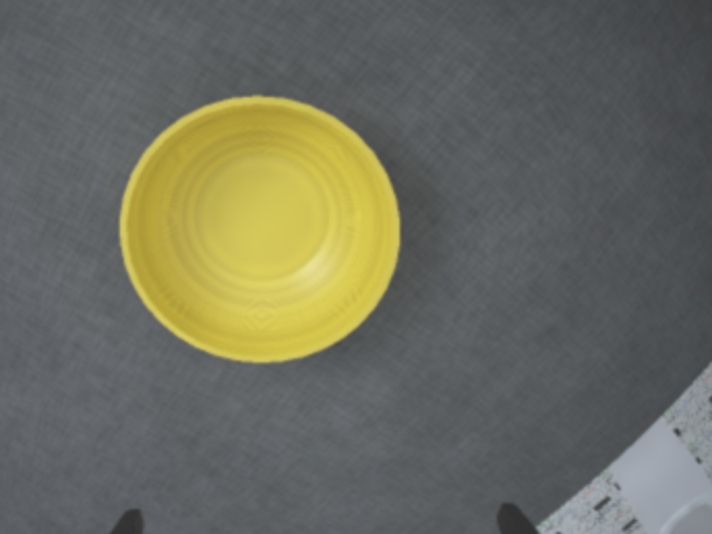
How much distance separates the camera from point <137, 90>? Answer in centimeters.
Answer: 21.4 centimetres
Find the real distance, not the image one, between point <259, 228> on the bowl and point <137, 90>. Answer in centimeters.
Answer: 9.3 centimetres
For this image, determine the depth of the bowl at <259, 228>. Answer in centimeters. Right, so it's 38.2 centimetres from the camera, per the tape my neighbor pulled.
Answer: 38.2 centimetres
